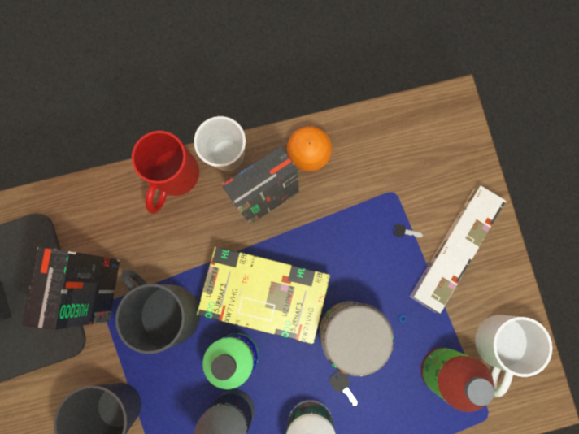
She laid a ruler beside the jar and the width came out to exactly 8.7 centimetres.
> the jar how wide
According to the information above, 8.7 centimetres.
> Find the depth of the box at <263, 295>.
It's 78.1 centimetres away.
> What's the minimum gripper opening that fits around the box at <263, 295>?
9.4 centimetres wide.
